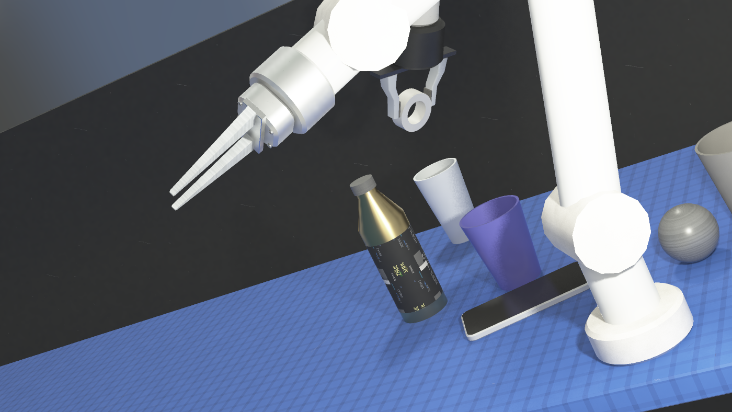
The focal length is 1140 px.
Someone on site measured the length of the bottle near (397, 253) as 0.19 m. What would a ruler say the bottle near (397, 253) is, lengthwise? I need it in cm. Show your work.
Actual size ≈ 19.0 cm (given)
There's nothing to calculate: the length is 19.0 cm.
